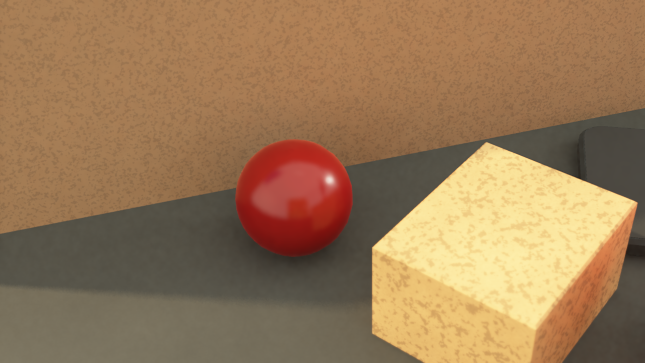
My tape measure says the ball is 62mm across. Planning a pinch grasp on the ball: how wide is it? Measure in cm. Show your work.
Actual size ≈ 6.2 cm, as given
No estimate is needed, so the answer is 6.2 cm.
